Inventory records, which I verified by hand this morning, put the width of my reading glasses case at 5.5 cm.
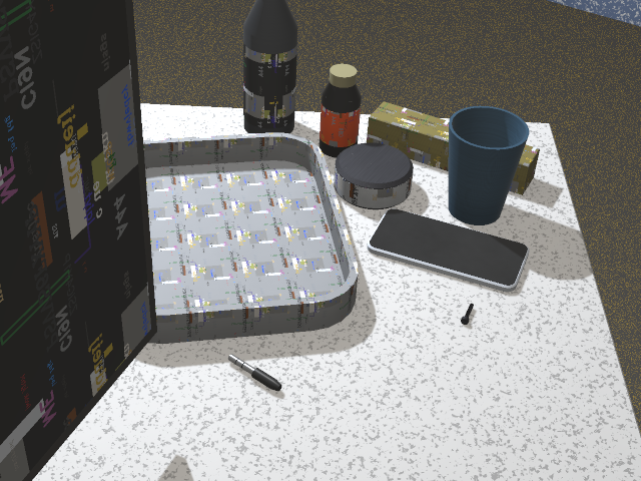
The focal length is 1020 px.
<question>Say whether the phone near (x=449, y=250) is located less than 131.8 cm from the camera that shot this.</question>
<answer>Yes.</answer>
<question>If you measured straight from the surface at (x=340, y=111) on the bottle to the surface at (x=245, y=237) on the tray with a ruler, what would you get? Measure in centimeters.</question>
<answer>19.2 cm.</answer>
